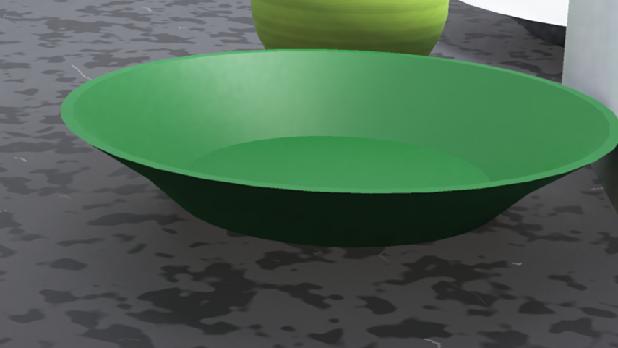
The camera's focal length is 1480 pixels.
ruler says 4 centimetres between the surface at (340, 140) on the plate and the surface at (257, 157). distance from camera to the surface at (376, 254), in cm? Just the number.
45.9
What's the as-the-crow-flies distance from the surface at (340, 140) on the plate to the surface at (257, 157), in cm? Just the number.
4
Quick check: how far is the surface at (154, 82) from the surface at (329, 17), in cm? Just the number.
9.4
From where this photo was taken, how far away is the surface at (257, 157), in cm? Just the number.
53.7
